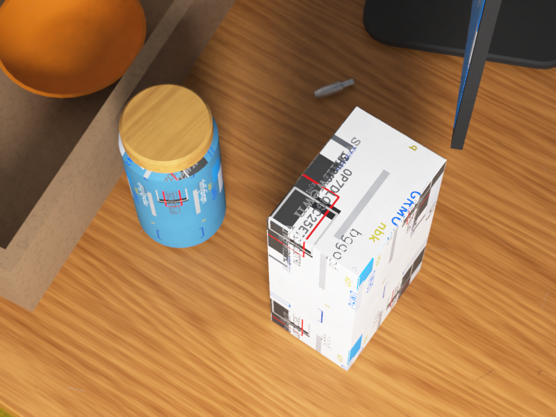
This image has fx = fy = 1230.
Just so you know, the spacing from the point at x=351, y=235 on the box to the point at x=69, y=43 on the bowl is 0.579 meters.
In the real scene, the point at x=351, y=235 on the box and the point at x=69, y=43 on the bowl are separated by 0.579 meters, point to point.
